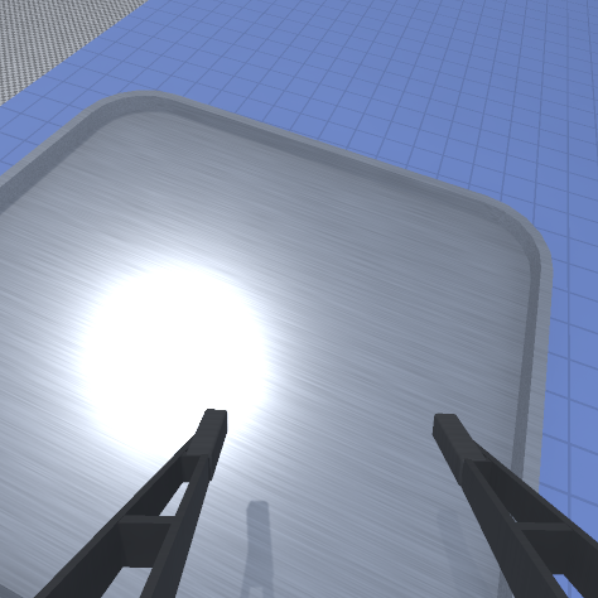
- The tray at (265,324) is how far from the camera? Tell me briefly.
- Roughly 19.9 centimeters from the viewpoint.
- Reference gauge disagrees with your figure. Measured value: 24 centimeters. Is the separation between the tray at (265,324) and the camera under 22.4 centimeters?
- No
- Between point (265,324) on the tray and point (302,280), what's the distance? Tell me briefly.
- I get 3.9 centimeters.
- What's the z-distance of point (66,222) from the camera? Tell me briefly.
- 26.9 centimeters from the camera.
